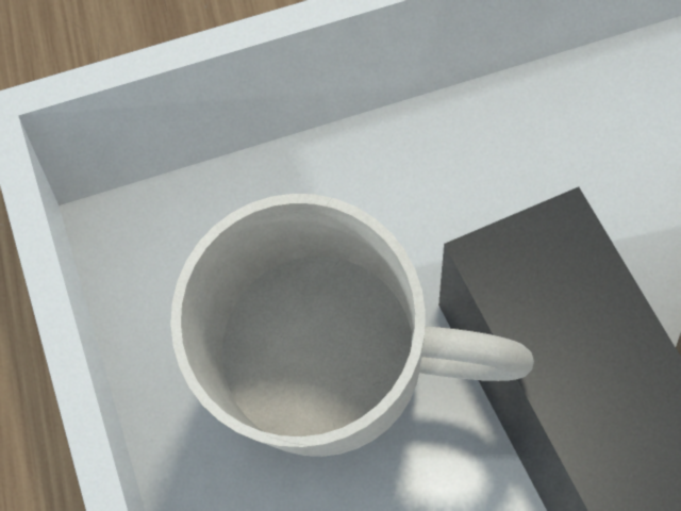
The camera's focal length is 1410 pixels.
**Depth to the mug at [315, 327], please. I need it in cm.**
52.4 cm.

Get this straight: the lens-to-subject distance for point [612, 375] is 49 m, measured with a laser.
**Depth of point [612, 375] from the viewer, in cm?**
49 m can't be right. It looks like about 48.7 cm.

